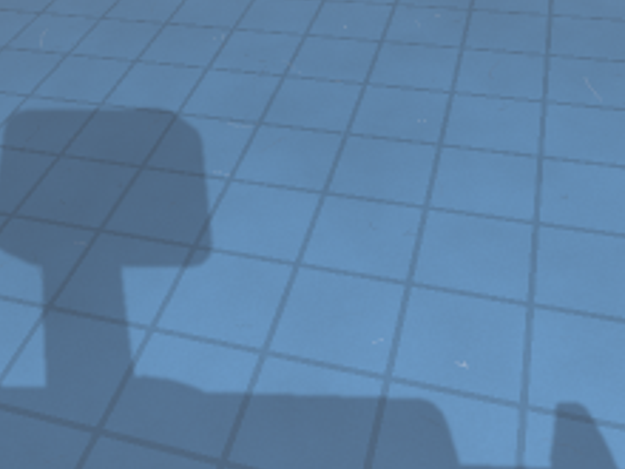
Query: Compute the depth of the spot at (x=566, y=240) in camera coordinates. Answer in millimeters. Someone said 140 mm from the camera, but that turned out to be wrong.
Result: roughly 171 mm
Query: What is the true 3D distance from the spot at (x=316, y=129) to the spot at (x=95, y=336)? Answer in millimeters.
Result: roughly 95 mm
